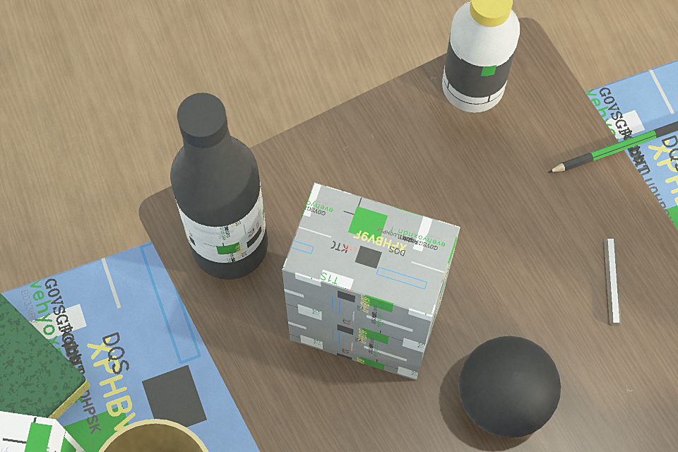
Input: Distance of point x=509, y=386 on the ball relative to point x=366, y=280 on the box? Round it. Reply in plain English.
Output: I get 0.15 m.
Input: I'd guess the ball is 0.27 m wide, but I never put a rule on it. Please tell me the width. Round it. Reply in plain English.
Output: About 0.07 m.
